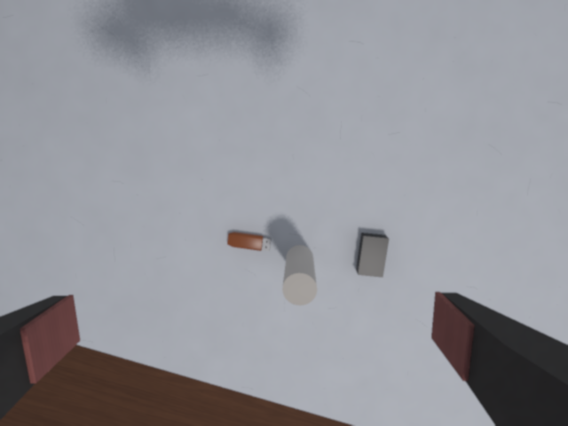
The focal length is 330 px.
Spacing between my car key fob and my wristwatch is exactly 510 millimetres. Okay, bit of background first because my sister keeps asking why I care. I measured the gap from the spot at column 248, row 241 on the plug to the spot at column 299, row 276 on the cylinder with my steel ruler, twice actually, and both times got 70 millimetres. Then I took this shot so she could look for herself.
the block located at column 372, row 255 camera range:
264 millimetres
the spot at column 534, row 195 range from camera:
259 millimetres
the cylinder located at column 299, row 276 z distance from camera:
217 millimetres
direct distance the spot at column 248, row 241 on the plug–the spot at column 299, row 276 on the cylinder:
70 millimetres
